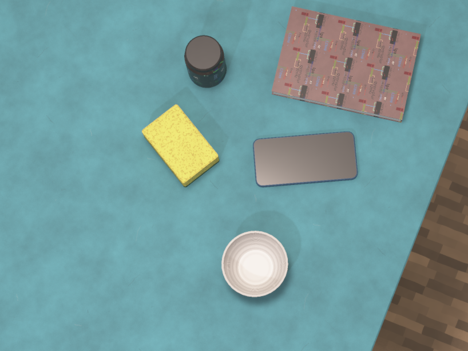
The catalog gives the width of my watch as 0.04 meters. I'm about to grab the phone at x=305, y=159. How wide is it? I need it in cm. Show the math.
Distance from the camera ≈ 239.7 cm
Endpoints: (303, 135), (307, 183)
Size in the image = √((307 − 303)² + (183 − 135)²) = 48 px
Focal length ≈ 1540 px
Actual size = distance from the camera × size in the image ÷ focal length = 239.7 × 48 ÷ 1540 = 7.5 cm
